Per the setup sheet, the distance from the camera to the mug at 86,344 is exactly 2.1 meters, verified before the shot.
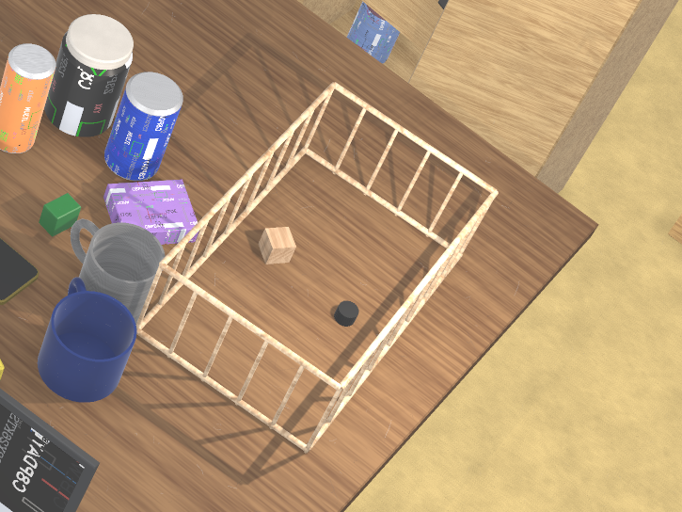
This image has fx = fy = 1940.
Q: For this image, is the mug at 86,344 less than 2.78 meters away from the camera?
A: Yes.
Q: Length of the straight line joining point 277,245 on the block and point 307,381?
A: 0.17 meters.
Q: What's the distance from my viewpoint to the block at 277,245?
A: 2.24 meters.
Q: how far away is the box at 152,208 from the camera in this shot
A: 2.22 meters.
